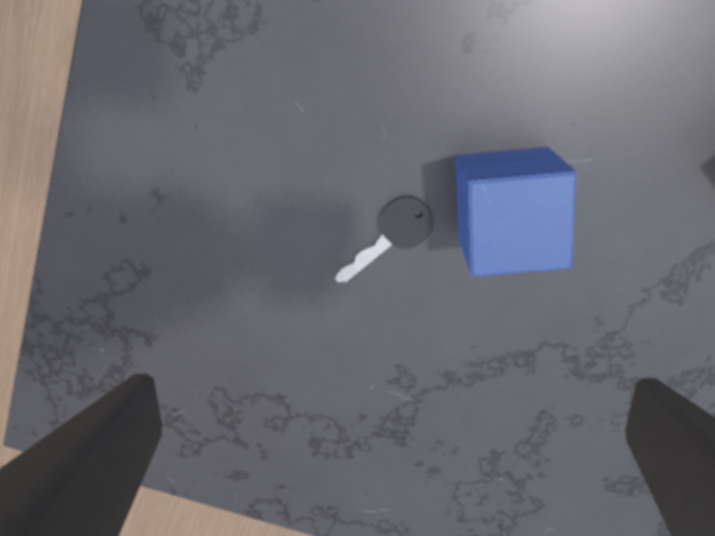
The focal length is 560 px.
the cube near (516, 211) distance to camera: 21.2 centimetres.
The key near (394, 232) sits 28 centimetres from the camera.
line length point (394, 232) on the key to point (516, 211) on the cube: 6.9 centimetres.
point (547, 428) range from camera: 33.5 centimetres.
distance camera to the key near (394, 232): 28 centimetres.
